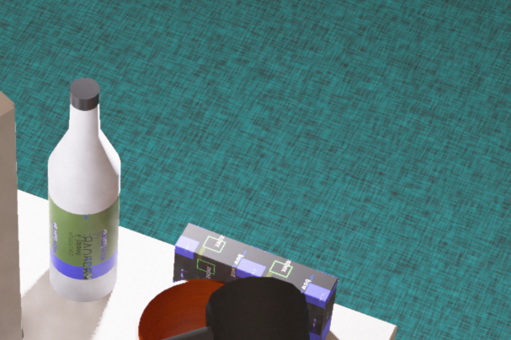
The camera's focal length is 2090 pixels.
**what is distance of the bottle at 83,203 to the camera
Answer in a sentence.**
The camera depth at the bottle at 83,203 is 2.18 meters.

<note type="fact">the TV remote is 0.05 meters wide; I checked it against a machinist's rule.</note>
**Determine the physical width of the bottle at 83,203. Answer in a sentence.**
Edge to edge, the bottle at 83,203 spans 0.07 meters.

